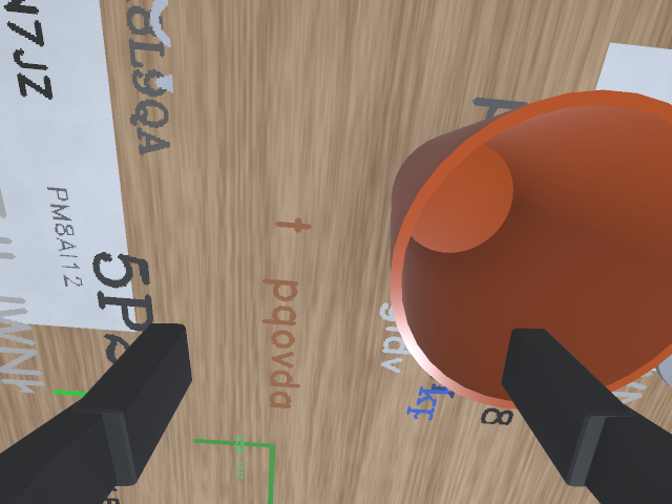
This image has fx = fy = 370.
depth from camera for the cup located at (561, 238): Estimated at 147mm.
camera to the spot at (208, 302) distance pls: 204mm.
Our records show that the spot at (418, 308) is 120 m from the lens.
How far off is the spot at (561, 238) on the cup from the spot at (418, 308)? I get 71mm.
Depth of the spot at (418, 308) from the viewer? 120 m can't be right. It looks like about 124mm.
